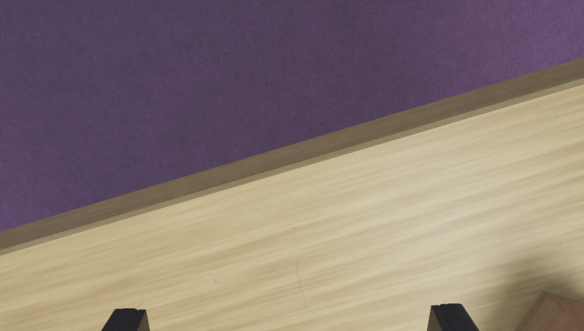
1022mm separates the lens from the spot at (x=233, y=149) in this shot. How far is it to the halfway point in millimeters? 511mm.
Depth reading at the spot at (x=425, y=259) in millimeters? About 198mm.
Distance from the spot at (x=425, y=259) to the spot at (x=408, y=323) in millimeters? About 39mm.
